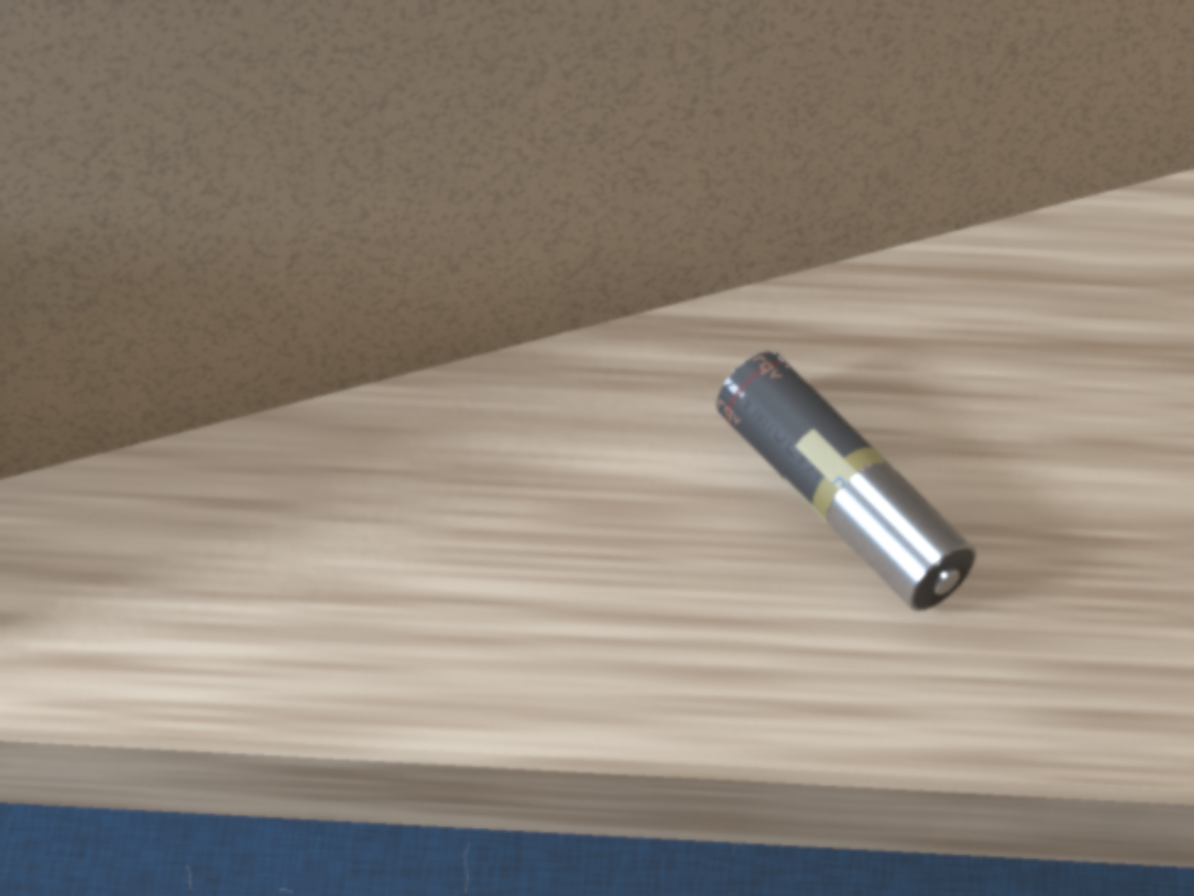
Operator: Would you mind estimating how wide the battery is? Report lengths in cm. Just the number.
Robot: 1.7
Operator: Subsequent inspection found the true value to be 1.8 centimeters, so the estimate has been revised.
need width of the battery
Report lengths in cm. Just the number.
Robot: 1.8
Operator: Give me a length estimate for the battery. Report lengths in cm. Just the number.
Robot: 7.1
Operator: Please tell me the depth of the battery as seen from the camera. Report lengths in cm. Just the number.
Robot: 66.5
